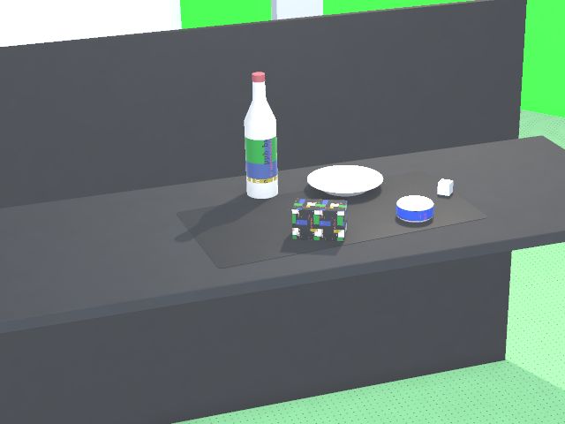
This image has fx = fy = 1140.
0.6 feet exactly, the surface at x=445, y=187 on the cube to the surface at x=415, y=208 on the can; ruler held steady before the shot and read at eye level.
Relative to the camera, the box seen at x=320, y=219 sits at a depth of 8.3 feet.
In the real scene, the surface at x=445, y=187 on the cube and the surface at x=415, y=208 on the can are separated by 0.6 feet, point to point.
